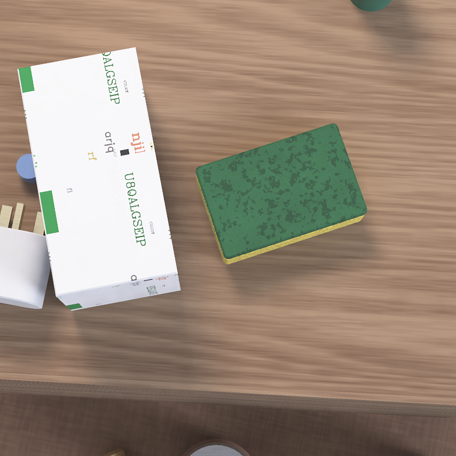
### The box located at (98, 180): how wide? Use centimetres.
7 centimetres or so.

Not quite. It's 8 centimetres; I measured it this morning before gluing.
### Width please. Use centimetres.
8 centimetres, going by the figure you gave.

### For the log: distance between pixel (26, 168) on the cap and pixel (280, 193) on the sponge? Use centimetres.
Straight line: 19 centimetres.

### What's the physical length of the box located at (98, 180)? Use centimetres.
It's 17 centimetres long.

